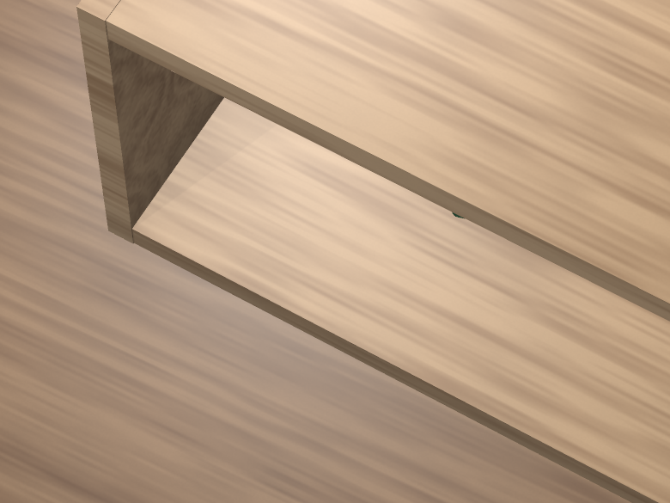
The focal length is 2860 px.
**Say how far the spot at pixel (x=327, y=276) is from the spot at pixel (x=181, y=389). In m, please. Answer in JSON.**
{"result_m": 0.079}

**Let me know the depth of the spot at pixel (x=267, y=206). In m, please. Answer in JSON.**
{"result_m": 1.238}

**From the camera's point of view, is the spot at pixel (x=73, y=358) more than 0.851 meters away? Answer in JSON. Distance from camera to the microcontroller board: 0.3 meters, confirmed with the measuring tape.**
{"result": true}

